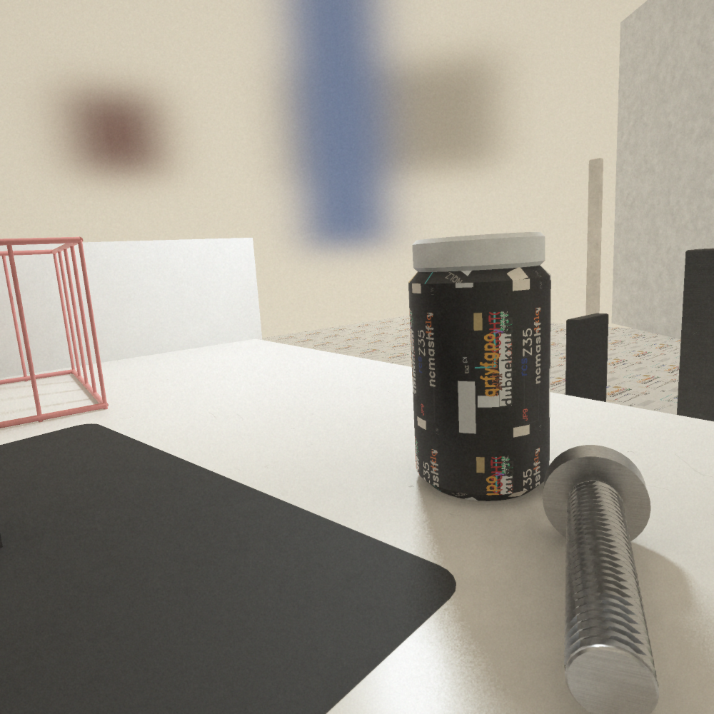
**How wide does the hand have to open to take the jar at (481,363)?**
6.4 centimeters

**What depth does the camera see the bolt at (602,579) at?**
14 centimeters

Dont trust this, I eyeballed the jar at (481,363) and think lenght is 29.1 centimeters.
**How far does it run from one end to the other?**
12.1 centimeters

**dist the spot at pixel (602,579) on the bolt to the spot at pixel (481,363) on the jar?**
10.7 centimeters

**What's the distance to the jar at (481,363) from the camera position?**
23.1 centimeters

